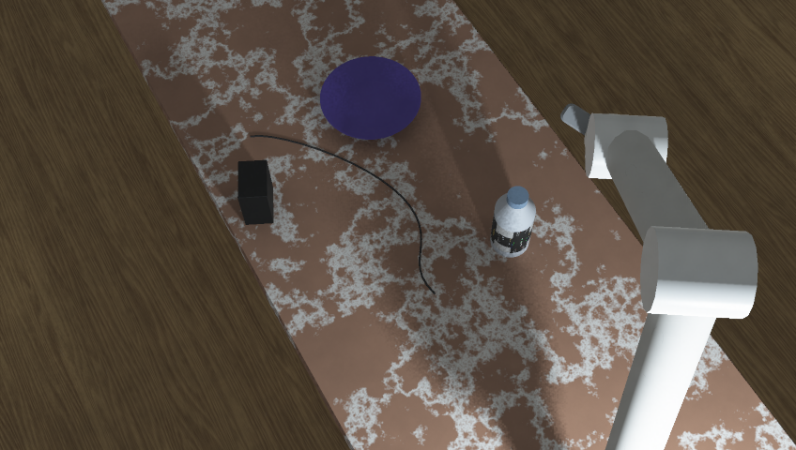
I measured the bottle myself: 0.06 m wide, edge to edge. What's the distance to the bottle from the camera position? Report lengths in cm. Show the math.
Actual size = 6.0 cm (as stated)
Opposite edges: (492, 217), (532, 225)
Size in pixels = √((532 − 492)² + (225 − 217)²) = 41 px
Focal length ≈ 1020 px
Distance = focal length × actual size ÷ size in pixels = 1020 × 6.0 ÷ 41 = 149.3 cm
